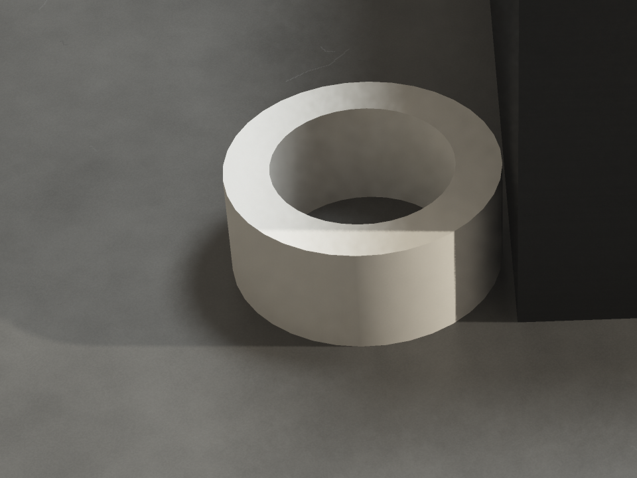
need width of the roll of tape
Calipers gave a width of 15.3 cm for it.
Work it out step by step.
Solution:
True size ≈ 15.3 cm (as stated)
There's nothing to calculate: the width is 15.3 cm.
